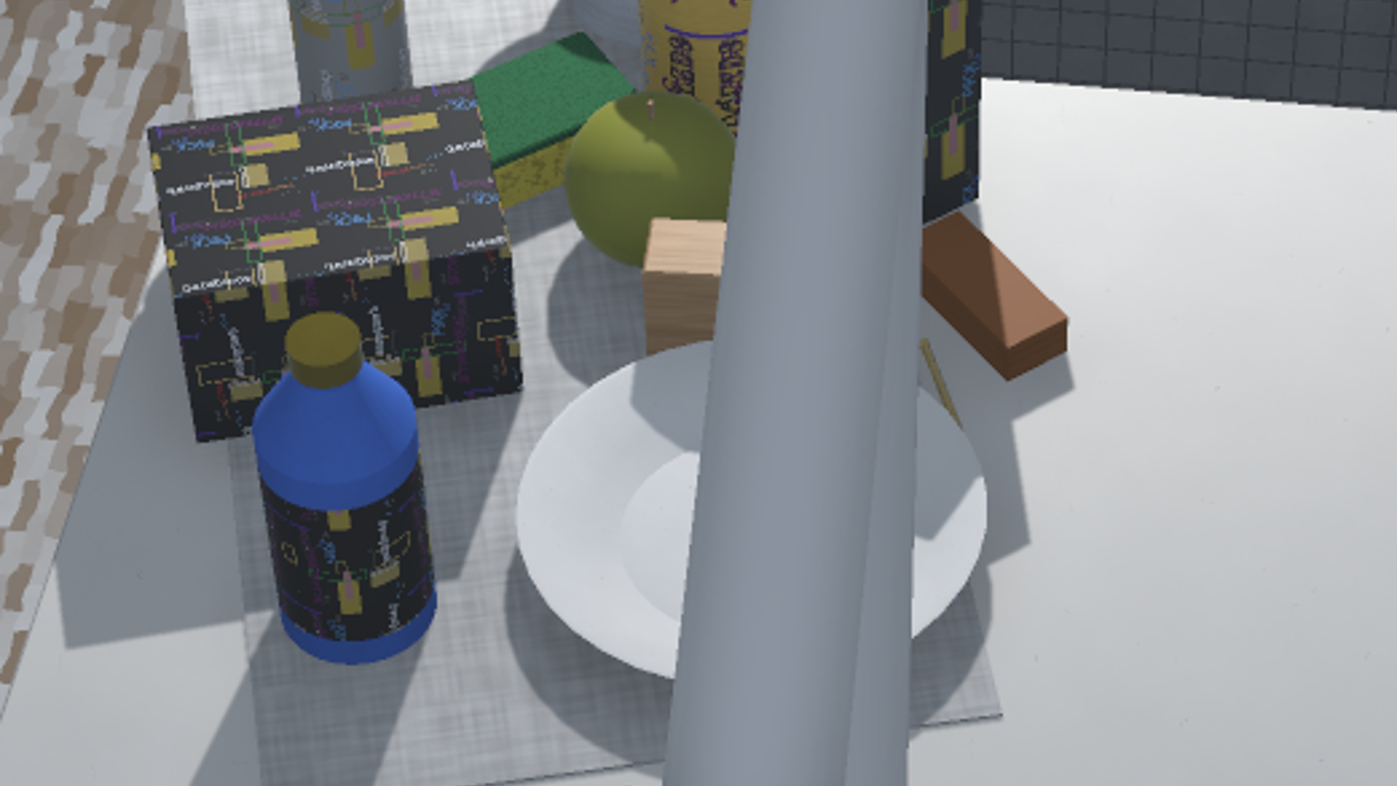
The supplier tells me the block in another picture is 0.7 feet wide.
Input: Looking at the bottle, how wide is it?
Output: ~0.2 feet
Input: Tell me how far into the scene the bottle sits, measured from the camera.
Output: ~5.9 feet
